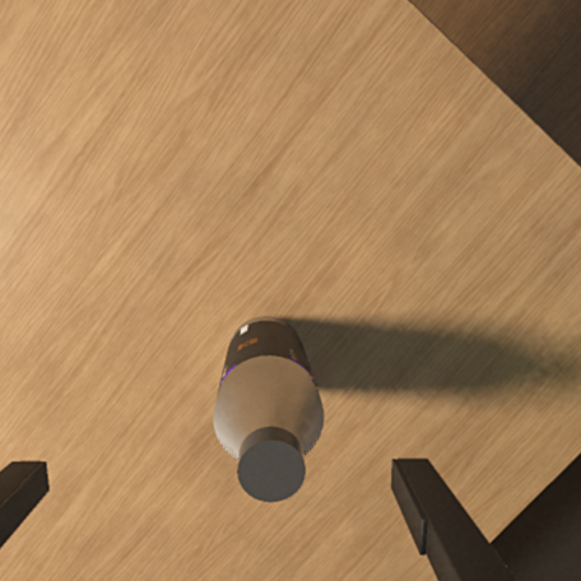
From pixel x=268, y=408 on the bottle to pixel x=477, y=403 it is 23.9 centimetres.
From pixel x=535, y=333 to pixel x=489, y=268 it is 6.9 centimetres.
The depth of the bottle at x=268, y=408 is 21.6 centimetres.
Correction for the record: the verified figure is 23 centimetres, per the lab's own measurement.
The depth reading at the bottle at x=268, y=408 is 23 centimetres.
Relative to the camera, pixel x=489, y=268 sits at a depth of 38.6 centimetres.
